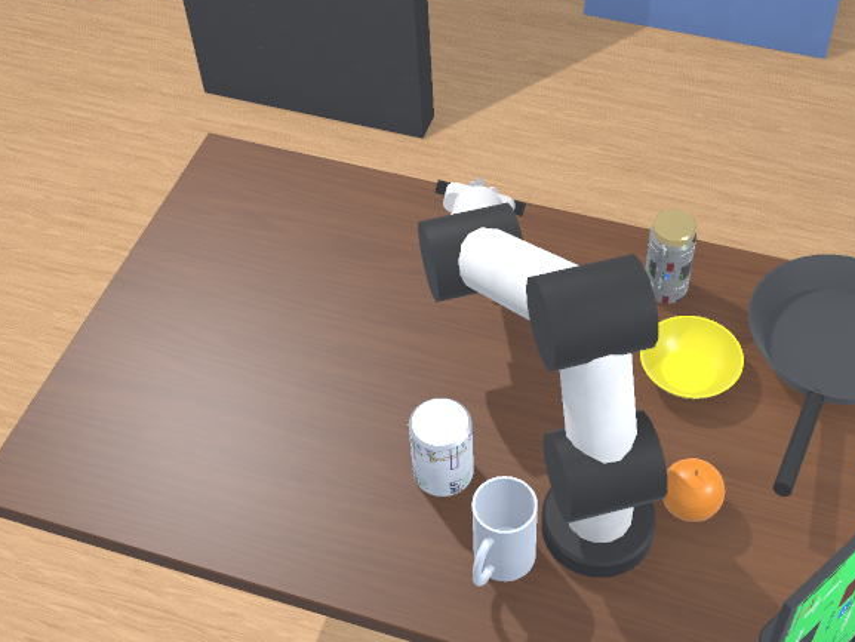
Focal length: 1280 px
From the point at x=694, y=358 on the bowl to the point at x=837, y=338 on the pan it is 0.19 meters.
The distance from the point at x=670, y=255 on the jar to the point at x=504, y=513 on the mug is 0.41 meters.
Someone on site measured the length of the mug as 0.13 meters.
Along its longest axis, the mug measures 0.13 meters.
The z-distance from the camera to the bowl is 1.75 meters.
